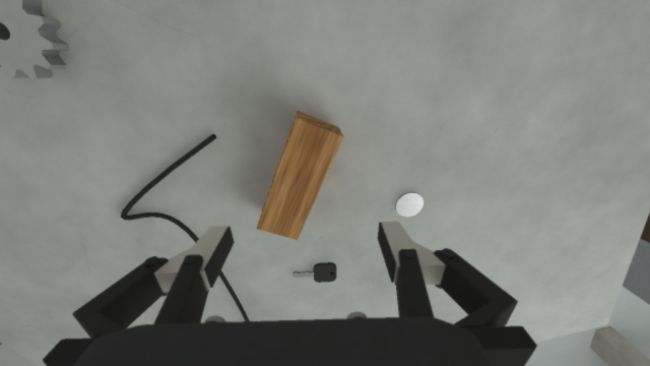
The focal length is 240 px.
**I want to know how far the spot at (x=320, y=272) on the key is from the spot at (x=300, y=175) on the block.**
approximately 0.124 metres

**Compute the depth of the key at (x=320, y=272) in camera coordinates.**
approximately 0.243 metres

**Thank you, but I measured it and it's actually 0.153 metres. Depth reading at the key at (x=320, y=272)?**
0.153 metres

